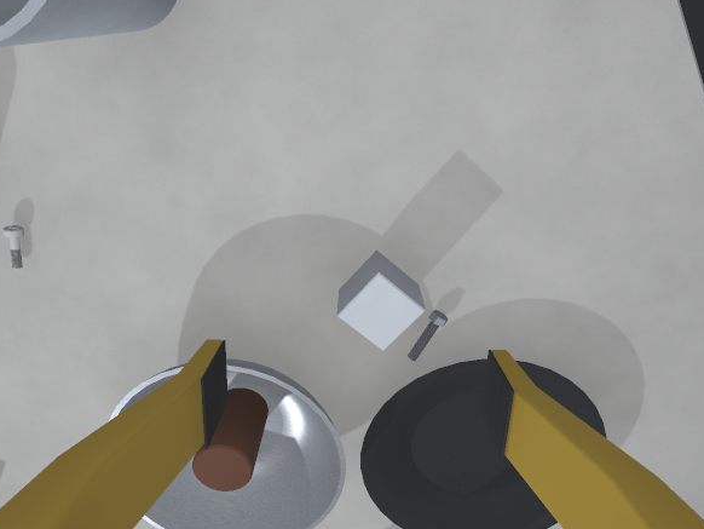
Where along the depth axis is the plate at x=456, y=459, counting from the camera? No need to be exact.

About 0.32m from the camera.

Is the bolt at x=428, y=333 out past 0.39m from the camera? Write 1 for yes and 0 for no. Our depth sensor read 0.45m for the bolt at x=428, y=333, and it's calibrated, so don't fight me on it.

1

